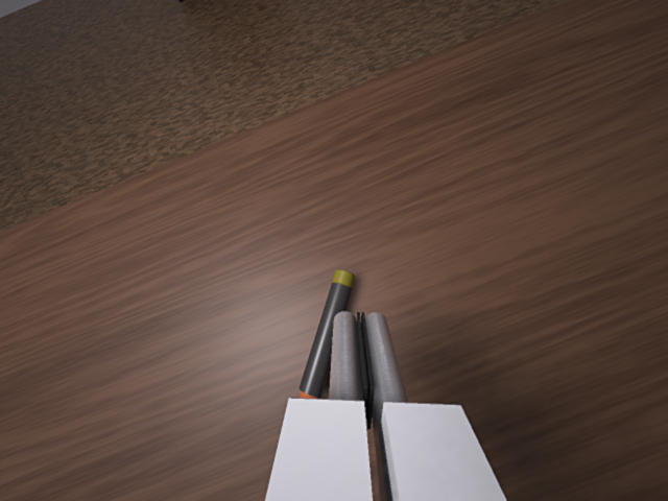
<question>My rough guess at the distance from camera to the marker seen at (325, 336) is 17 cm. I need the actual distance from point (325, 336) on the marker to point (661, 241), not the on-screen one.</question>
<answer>Approx. 28.3 cm</answer>
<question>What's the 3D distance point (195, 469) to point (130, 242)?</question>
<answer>Approx. 24 cm</answer>
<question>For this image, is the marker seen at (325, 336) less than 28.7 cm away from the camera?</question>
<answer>Yes</answer>
